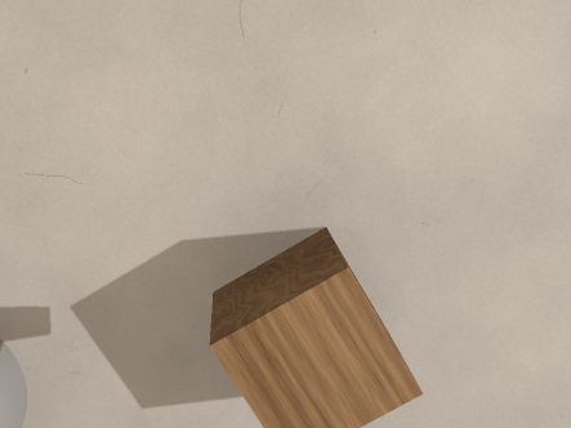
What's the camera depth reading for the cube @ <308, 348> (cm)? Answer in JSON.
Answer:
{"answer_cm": 16.7}
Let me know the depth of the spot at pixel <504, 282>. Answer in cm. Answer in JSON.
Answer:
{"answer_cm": 20.9}
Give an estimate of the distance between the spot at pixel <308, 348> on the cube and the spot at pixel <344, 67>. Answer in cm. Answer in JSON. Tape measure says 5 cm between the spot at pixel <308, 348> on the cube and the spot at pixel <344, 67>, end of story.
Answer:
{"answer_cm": 5}
